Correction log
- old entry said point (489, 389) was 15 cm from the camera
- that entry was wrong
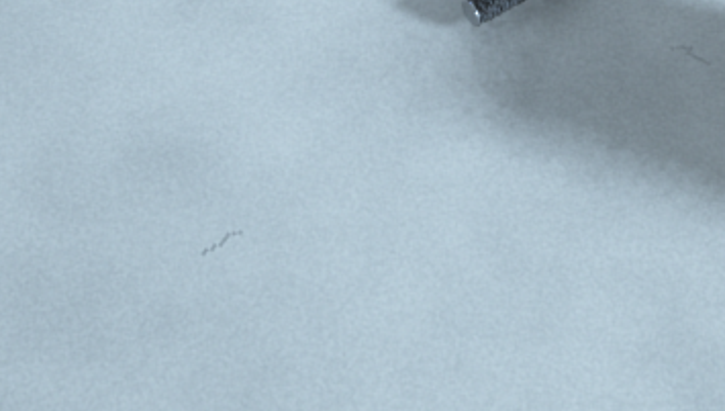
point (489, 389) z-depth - 20.8 cm.
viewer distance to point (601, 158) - 22.7 cm.
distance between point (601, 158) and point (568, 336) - 3.5 cm.
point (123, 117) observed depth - 23.2 cm.
